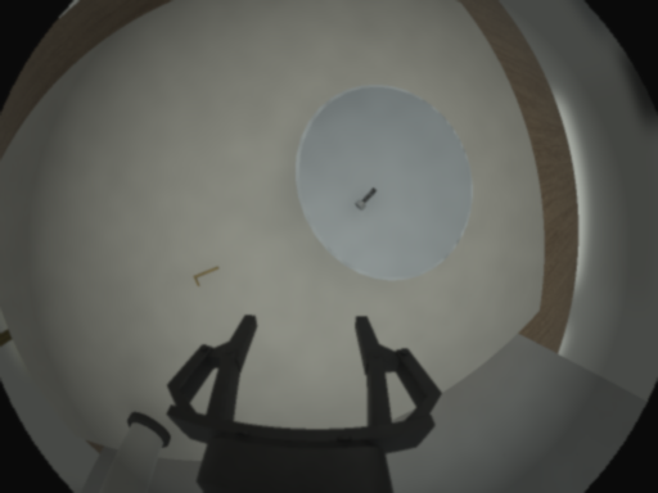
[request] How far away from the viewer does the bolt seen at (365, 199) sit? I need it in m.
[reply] 0.222 m
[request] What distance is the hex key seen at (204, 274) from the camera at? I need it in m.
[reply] 0.207 m
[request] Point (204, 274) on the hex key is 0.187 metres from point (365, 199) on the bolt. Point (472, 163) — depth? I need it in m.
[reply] 0.262 m
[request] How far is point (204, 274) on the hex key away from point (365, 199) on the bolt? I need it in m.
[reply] 0.187 m
